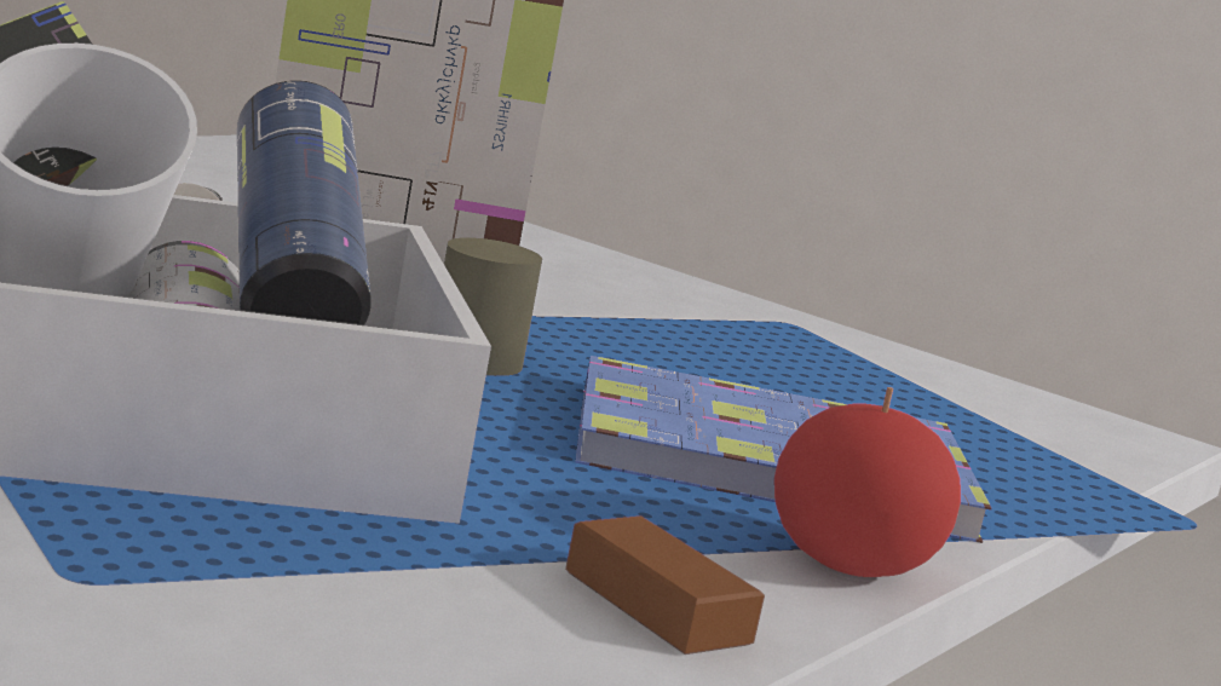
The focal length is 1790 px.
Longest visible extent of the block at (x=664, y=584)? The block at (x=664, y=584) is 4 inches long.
4 inches.
